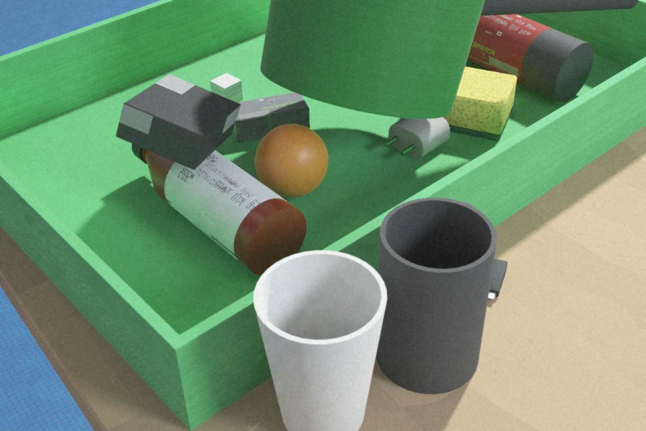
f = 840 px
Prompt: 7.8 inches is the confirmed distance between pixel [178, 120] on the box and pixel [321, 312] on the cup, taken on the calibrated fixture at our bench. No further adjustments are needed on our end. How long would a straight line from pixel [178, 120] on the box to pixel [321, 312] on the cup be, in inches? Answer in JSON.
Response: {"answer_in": 7.8}

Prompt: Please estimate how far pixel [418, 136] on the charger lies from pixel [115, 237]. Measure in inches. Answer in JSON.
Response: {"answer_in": 10.6}

